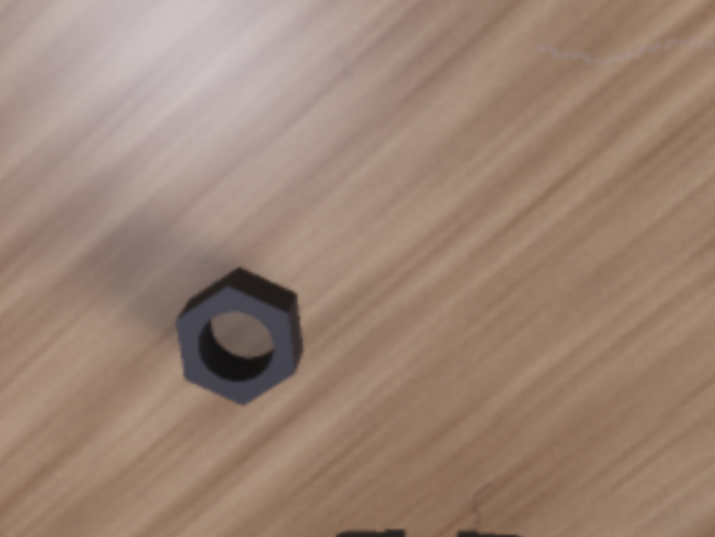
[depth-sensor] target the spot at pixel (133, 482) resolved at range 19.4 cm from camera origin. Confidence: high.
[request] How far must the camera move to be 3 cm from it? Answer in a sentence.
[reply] It works out to 16.4 cm.
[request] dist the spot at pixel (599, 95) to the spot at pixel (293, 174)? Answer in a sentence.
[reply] It comes to 4.6 cm.
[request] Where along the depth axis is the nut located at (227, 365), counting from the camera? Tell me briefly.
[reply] 18 cm.
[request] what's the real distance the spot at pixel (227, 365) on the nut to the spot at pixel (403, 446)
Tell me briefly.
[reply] Straight line: 3.1 cm.
